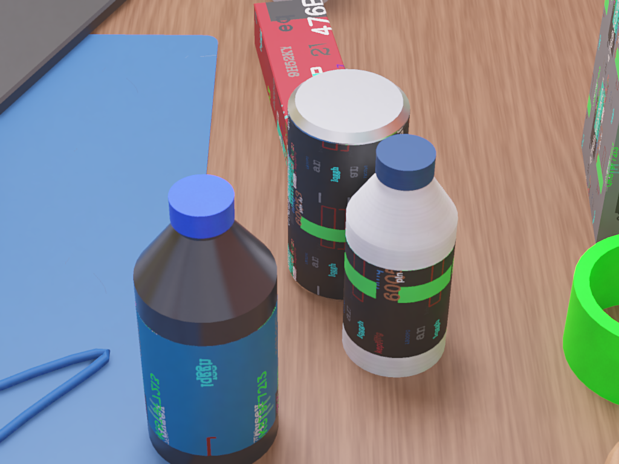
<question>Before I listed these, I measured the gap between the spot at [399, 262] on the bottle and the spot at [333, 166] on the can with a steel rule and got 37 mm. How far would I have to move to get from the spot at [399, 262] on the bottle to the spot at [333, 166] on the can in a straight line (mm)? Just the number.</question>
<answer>37</answer>
